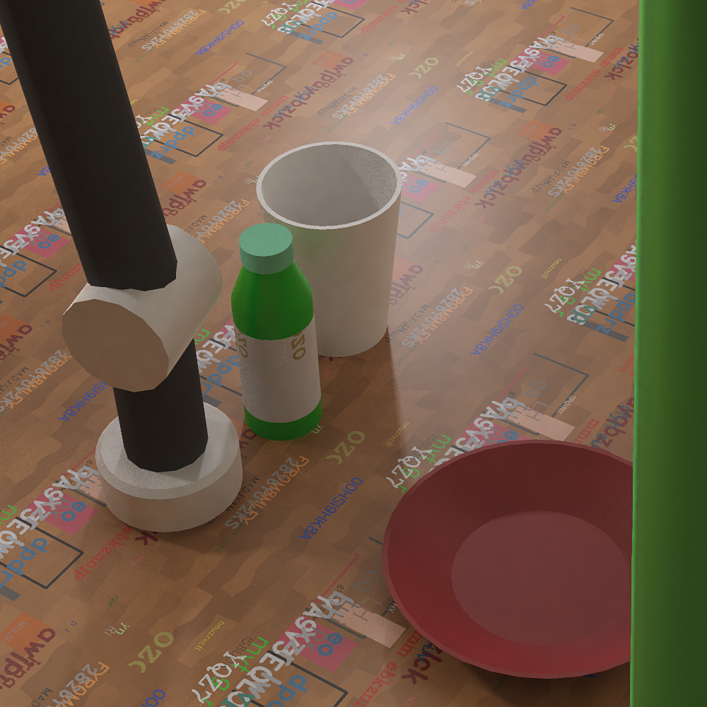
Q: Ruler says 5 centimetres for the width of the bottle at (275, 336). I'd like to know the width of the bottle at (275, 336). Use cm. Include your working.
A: Actual size ≈ 5.0 cm (from the question)
There's nothing to calculate: the width is 5.0 cm.
